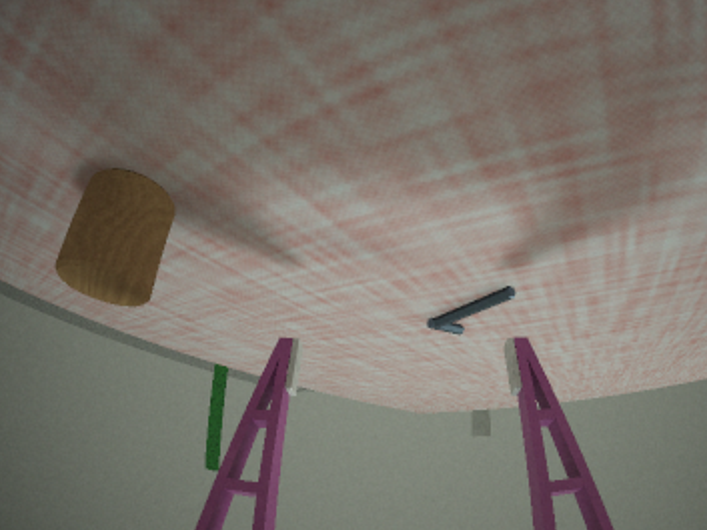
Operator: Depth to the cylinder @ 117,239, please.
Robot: 0.09 m
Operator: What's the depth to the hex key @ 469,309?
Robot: 0.167 m
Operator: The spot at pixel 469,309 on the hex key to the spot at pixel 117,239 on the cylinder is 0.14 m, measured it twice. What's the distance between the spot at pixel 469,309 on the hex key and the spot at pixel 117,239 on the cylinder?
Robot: 0.14 m
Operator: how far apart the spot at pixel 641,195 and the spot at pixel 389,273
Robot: 0.093 m
